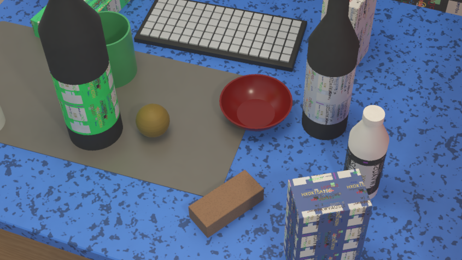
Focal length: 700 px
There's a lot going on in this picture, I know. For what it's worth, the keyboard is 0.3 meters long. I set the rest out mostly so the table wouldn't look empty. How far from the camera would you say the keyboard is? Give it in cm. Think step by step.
Real size = 30.0 cm (your figure)
Edges: (145, 17), (300, 46)
Size in pixels = √((300 - 145)² + (46 - 17)²) = 158 px
Depth = focal length · real size / size in pixels = 700 · 30.0 / 158 = 132.9 cm
